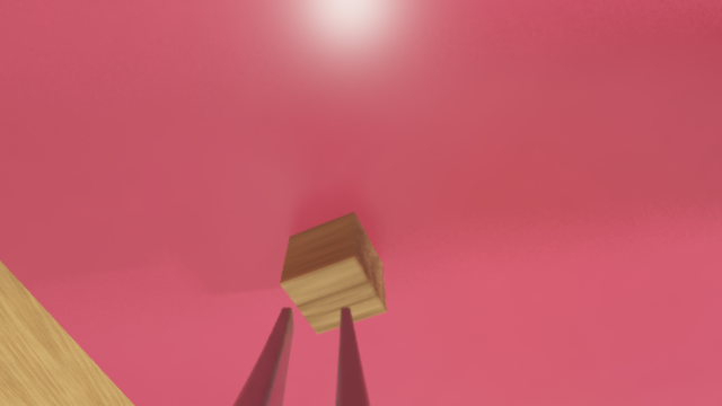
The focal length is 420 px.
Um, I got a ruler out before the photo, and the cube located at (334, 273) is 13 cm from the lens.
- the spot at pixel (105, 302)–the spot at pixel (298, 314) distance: 7.8 cm.
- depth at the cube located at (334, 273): 13 cm.
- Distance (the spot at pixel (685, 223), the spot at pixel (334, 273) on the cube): 13.1 cm.
